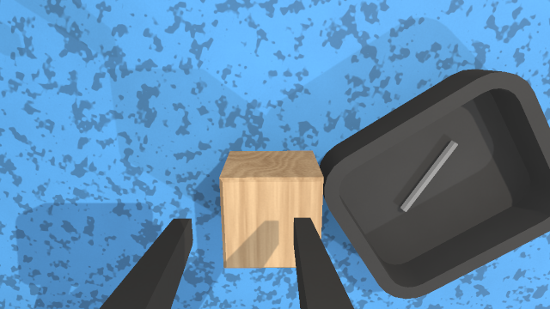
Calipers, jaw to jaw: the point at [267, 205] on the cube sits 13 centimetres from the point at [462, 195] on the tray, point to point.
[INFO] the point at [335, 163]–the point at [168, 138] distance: 10 centimetres.
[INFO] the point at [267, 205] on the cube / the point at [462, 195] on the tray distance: 13 centimetres.
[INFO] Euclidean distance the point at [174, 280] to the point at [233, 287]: 13 centimetres.
